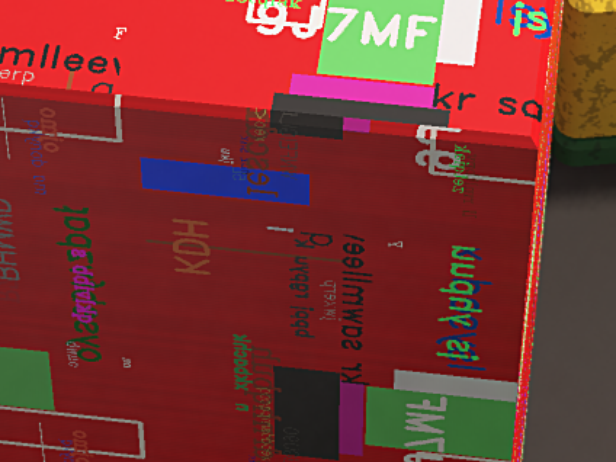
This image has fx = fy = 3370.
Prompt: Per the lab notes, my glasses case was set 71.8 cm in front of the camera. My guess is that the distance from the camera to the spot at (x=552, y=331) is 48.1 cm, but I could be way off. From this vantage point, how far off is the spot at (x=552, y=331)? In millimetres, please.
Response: 499 mm

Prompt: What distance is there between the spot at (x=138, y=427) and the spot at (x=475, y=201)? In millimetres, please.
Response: 55 mm

